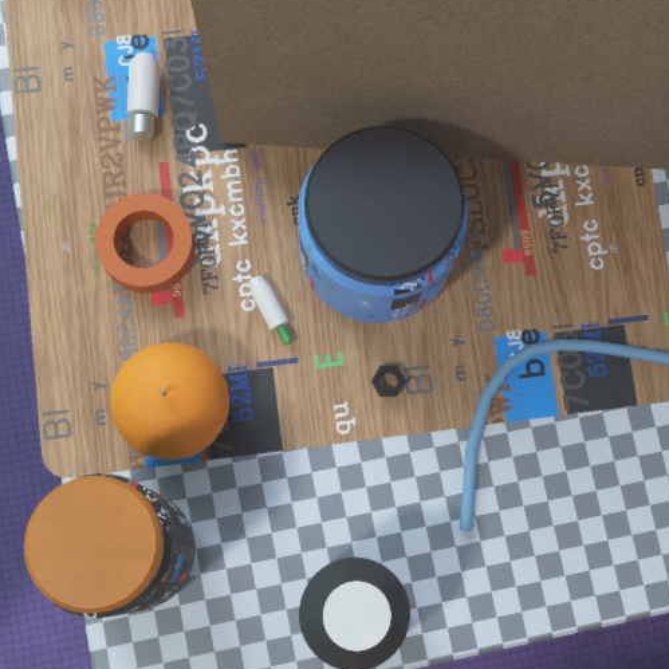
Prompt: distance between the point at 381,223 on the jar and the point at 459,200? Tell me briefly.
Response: About 40 mm apart.

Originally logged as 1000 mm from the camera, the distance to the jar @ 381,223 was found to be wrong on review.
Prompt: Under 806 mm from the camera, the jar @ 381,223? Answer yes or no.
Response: Yes

